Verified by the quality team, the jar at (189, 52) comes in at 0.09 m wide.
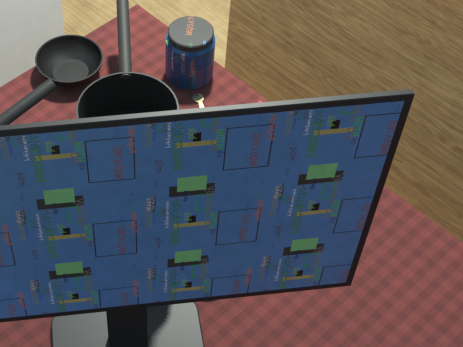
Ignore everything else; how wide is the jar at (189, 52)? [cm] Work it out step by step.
Actual span: about 9.0 cm, as given
There's nothing to calculate: the width is 9.0 cm.
